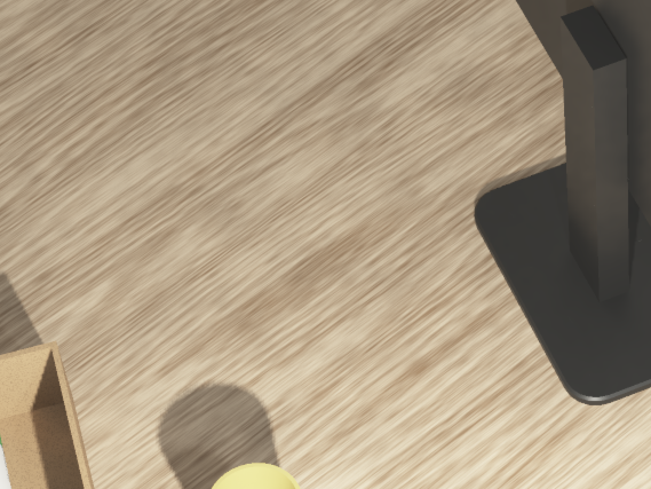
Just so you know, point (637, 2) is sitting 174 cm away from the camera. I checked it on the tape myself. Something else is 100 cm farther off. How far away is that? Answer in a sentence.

That comes to 274 cm.

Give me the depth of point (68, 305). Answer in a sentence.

It's 206 cm away.

